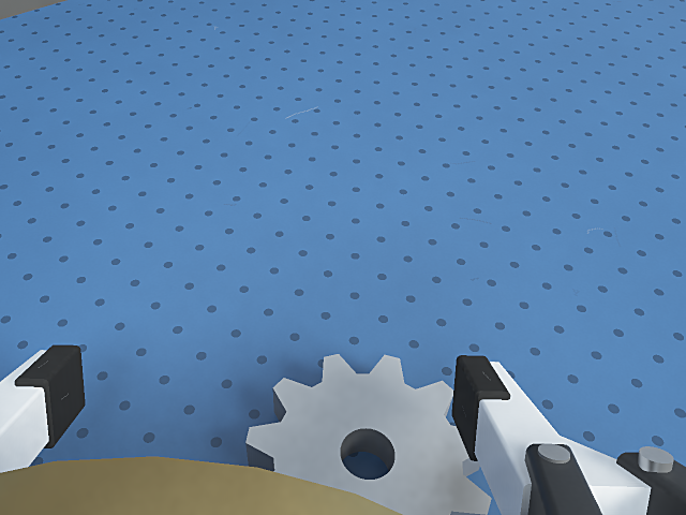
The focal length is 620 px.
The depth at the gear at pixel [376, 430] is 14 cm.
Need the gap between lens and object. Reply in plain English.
The gear at pixel [376, 430] is at a depth of 14 cm.

